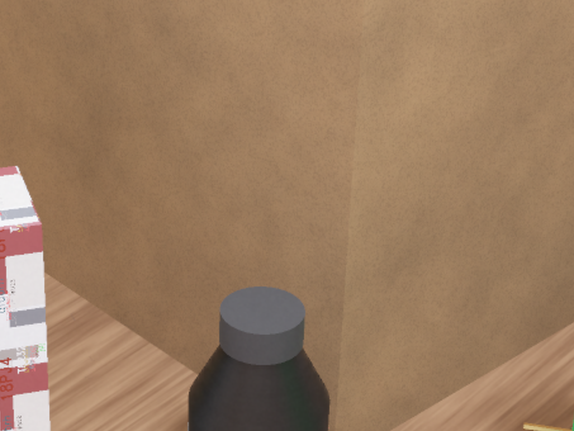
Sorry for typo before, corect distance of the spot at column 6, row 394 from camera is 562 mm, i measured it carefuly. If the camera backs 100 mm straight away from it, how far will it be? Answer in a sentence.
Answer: That would be 662 mm.
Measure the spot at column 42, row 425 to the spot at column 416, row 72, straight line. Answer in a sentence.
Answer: The segment joining the spot at column 42, row 425 and the spot at column 416, row 72 has a length of 181 mm.
